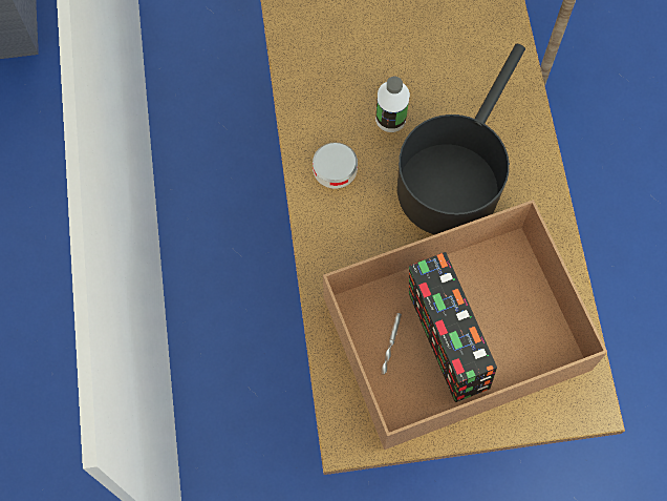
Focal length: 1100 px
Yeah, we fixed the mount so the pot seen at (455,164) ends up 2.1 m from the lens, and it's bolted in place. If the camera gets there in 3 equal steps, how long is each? 0.7 m
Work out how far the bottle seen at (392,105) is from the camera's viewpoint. About 2.04 m
